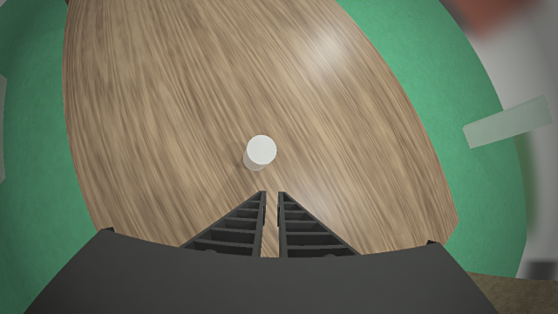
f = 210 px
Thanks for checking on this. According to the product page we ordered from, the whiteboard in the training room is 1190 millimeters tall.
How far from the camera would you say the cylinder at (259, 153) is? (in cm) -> 19.3 centimeters
